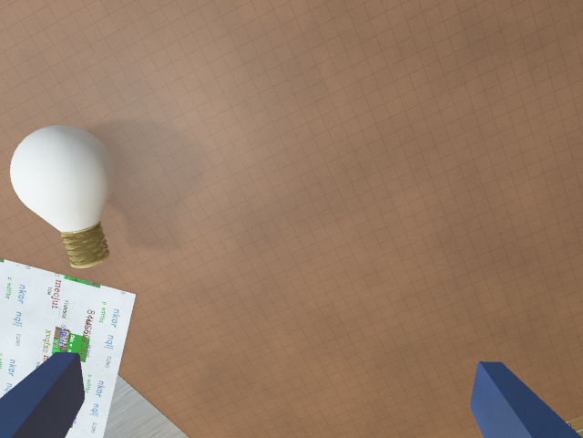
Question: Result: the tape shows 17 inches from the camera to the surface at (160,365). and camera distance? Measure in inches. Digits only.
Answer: 17

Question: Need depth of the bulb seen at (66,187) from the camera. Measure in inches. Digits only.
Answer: 12.1

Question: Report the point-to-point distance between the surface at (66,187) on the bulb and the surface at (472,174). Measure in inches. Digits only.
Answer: 11.3

